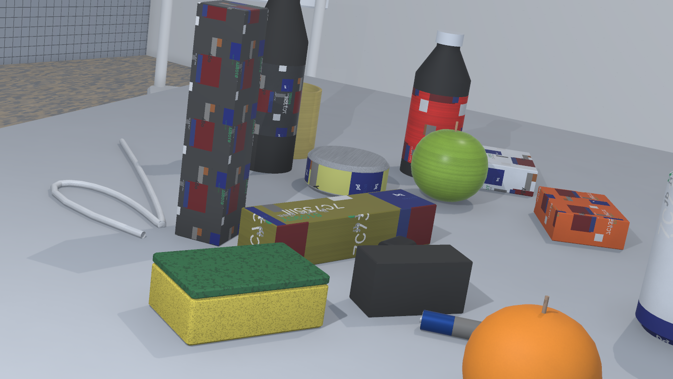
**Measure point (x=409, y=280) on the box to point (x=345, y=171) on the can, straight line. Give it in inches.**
10.8 inches

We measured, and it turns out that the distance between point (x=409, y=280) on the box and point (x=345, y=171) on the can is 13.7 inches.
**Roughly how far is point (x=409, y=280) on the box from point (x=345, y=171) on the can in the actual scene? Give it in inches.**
13.7 inches

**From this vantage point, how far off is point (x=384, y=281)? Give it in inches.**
34.8 inches

